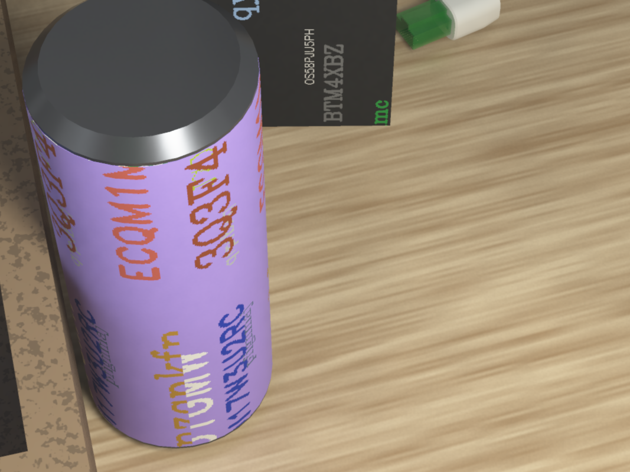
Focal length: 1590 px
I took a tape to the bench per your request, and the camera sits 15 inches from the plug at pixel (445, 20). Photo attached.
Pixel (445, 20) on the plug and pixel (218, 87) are 5.6 inches apart.
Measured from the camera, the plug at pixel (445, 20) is 15 inches away.
